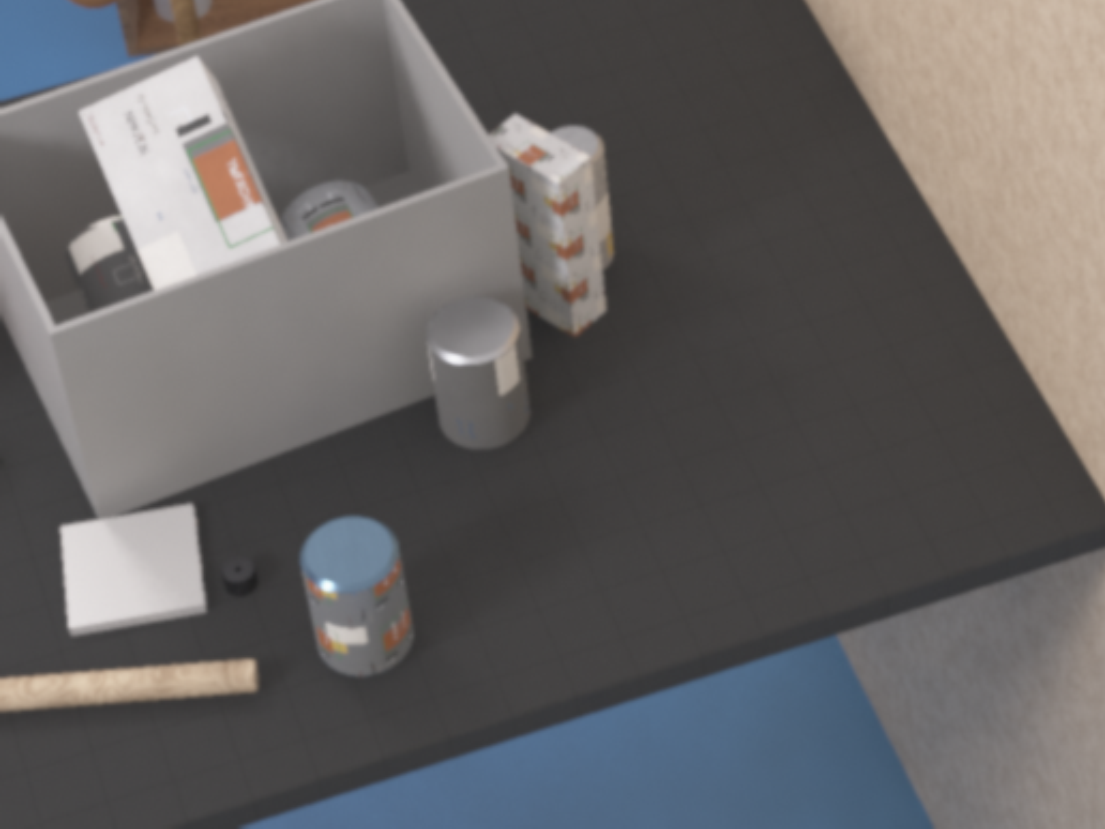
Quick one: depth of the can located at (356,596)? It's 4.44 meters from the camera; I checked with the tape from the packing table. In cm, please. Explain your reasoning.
Depth ~ 444.0 cm (from the question)
There's nothing to calculate: the depth is 444.0 cm.
